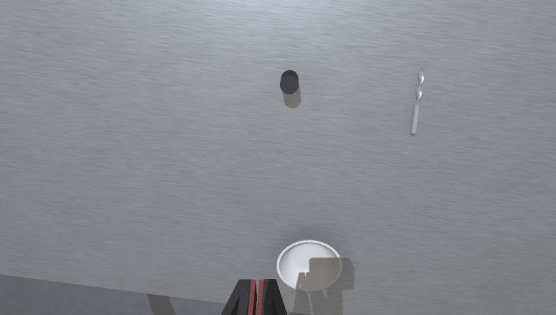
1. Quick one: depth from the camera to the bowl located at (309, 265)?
0.423 metres
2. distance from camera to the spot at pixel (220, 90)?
0.342 metres
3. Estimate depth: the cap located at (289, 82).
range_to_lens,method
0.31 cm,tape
I think there's been a mix-up: it looks like 0.306 metres, not 0.31 cm.
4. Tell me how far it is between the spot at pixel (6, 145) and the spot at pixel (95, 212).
0.12 metres
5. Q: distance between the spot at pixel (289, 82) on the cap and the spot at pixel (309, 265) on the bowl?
0.237 metres
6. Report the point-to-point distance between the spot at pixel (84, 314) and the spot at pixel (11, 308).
0.4 metres
